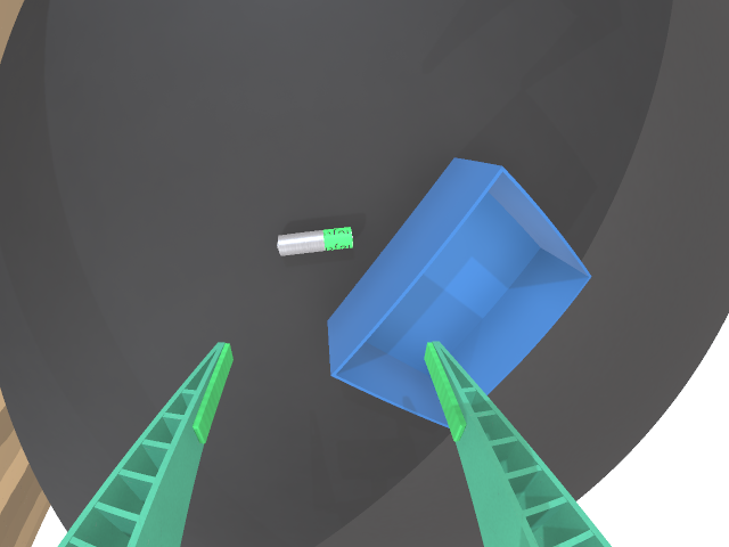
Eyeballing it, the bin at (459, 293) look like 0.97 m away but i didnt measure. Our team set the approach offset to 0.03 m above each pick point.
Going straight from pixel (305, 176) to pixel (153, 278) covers 0.15 m.
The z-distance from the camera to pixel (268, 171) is 0.2 m.
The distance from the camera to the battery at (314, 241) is 0.21 m.
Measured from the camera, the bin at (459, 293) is 0.26 m away.
